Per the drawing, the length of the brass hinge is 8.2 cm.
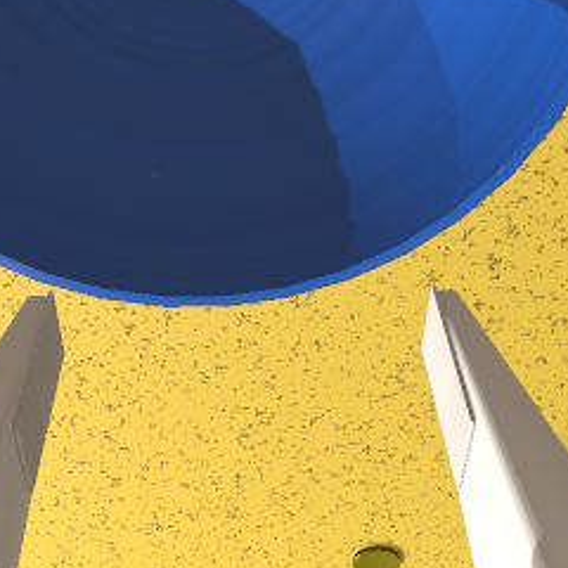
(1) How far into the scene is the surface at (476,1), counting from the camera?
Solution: roughly 17.3 cm
